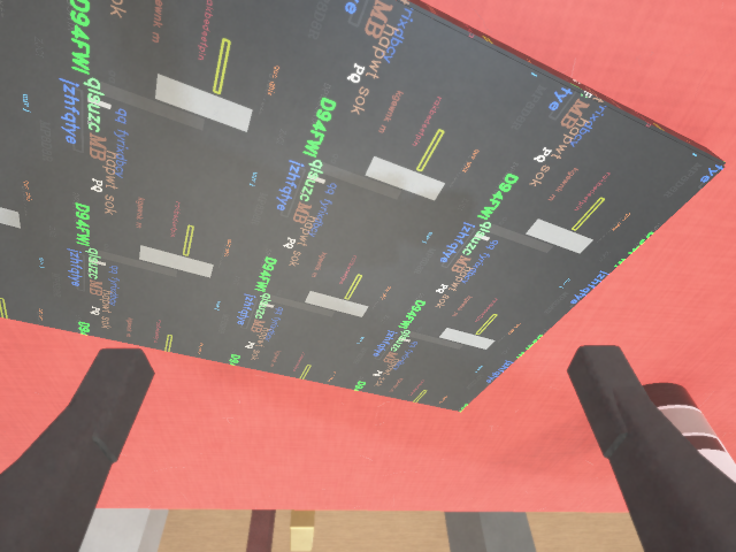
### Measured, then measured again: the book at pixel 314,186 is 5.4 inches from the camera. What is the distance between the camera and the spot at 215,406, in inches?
About 9.6 inches.

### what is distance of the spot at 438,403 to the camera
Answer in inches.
About 9 inches.

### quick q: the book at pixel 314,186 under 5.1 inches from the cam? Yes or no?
No.

